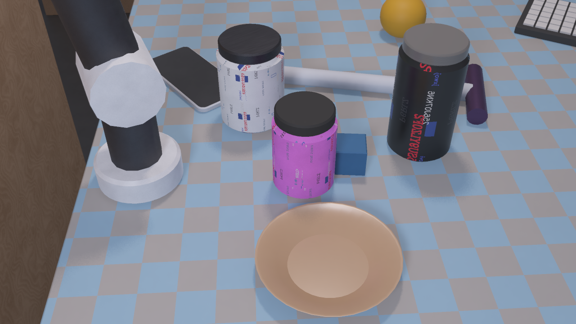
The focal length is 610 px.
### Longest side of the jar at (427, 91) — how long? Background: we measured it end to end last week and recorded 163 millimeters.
163 millimeters

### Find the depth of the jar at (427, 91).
671 millimeters

